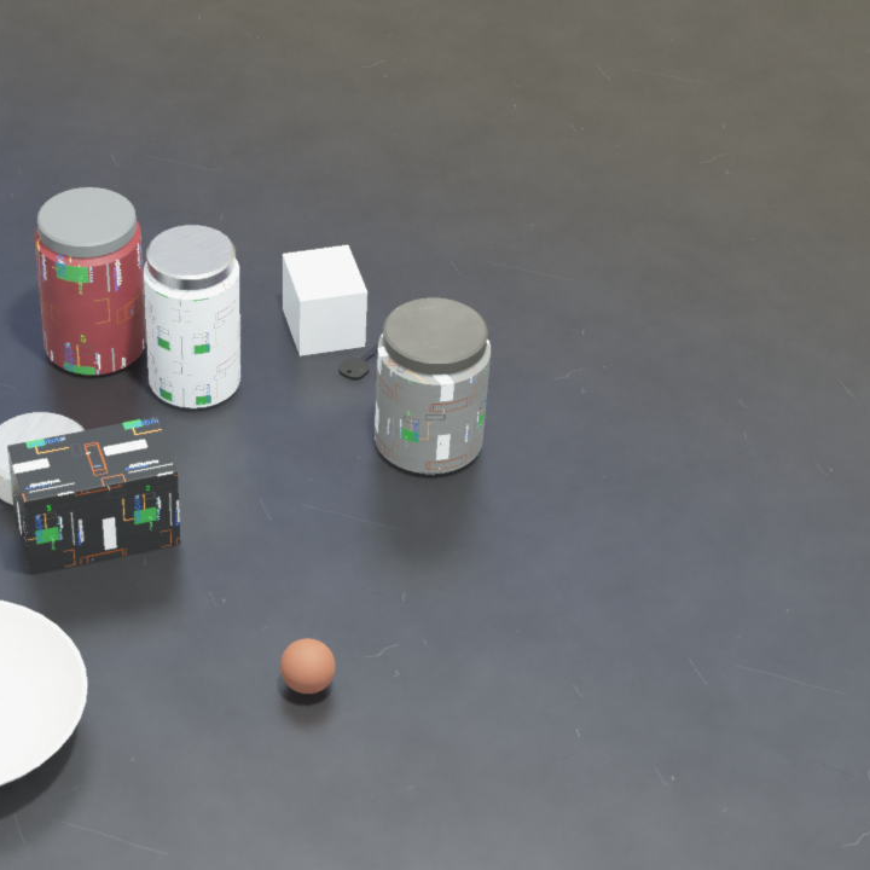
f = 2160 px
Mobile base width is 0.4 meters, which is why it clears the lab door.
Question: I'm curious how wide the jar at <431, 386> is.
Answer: The width across the jar at <431, 386> works out to 0.08 meters.

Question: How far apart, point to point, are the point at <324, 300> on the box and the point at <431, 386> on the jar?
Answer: The segment joining the point at <324, 300> on the box and the point at <431, 386> on the jar has a length of 0.18 meters.

